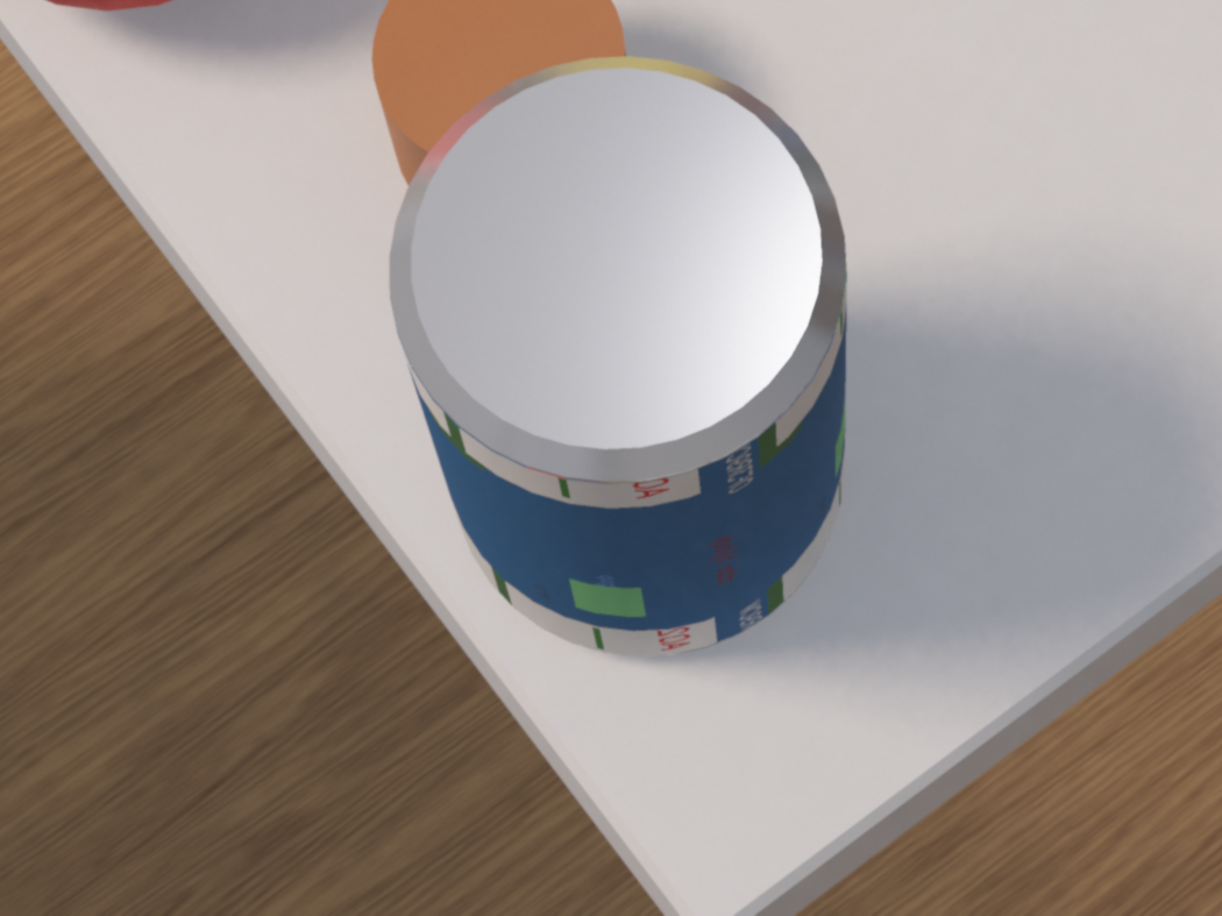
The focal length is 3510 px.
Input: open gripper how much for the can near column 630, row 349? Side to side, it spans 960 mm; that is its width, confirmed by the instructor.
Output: It looks closer to 72 mm, so I'd double-check that 960 mm.
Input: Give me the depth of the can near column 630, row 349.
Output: About 558 mm.
